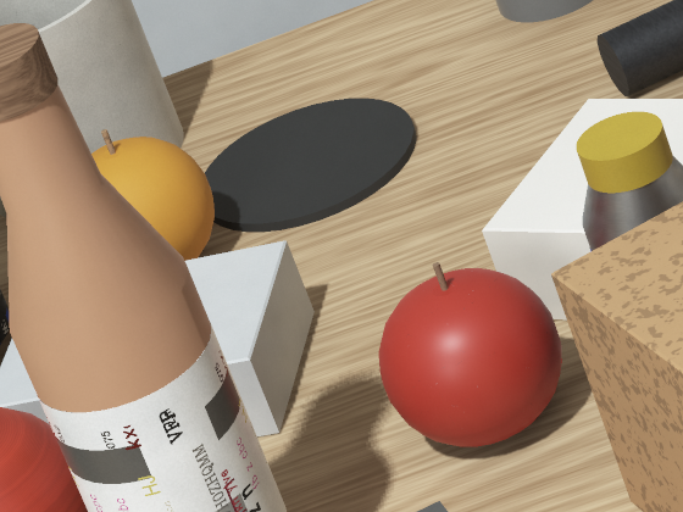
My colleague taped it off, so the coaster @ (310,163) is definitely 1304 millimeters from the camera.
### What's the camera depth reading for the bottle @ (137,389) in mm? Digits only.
1008

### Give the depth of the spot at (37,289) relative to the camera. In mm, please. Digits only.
1002

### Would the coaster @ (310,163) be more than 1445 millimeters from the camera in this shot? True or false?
False.

